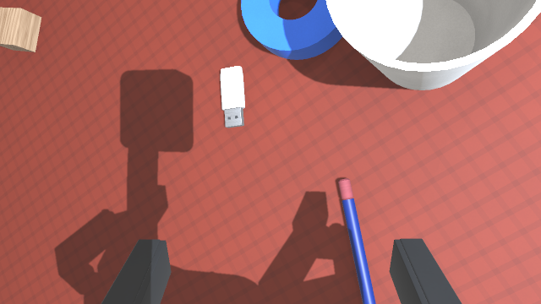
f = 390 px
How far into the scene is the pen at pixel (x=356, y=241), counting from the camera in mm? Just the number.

225

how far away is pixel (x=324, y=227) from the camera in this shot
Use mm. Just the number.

239

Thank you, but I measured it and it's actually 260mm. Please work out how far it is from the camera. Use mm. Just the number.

260

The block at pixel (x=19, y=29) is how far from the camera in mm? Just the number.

346

